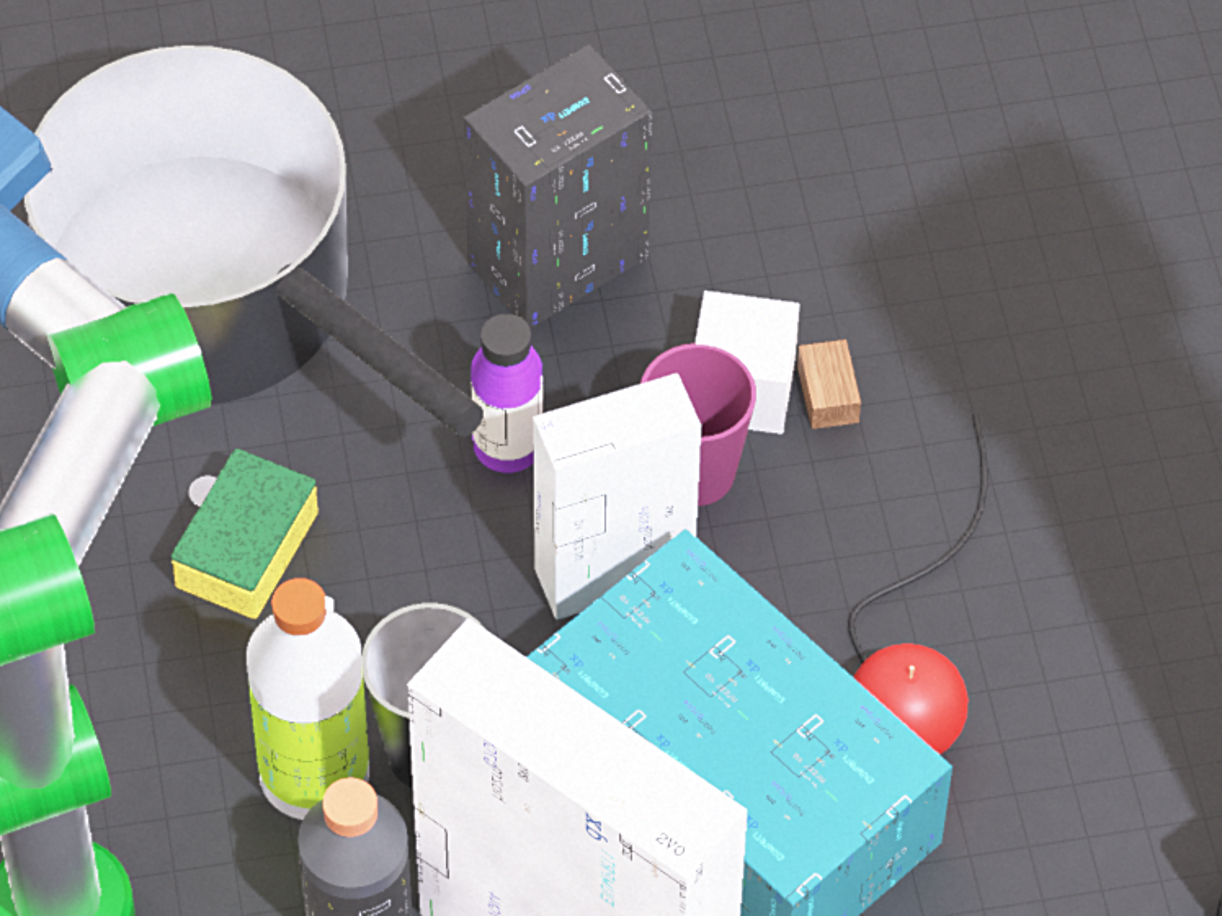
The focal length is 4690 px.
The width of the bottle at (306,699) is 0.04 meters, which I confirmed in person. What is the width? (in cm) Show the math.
Actual size ≈ 4.0 cm, as given
There's nothing to calculate: the width is 4.0 cm.
